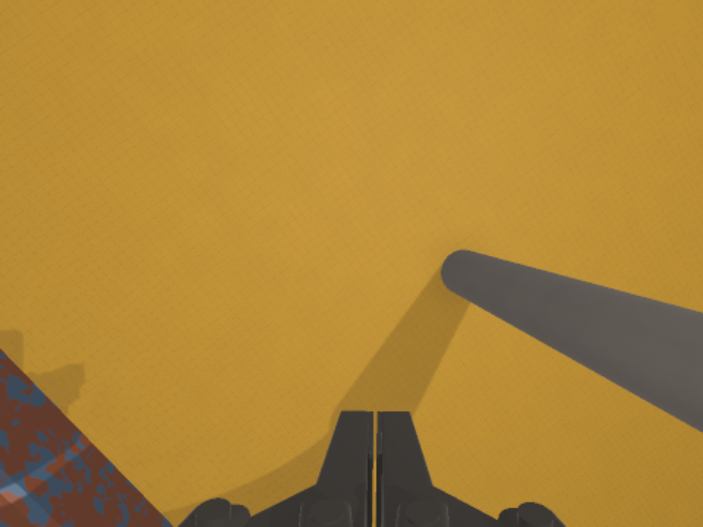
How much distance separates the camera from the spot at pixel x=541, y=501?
The distance between the lens and the spot at pixel x=541, y=501 is 100.2 cm.
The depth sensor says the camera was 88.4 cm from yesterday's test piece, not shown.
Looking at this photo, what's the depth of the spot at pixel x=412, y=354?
The depth of the spot at pixel x=412, y=354 is 92.5 cm.
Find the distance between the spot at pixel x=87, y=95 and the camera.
Along the camera's viewing axis, the spot at pixel x=87, y=95 is 80.2 cm out.
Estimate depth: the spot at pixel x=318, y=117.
The range from the camera to the spot at pixel x=318, y=117 is 84.7 cm.
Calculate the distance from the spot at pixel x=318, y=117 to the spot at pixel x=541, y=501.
Measured in 3D, the distance from the spot at pixel x=318, y=117 to the spot at pixel x=541, y=501 is 93.9 cm.
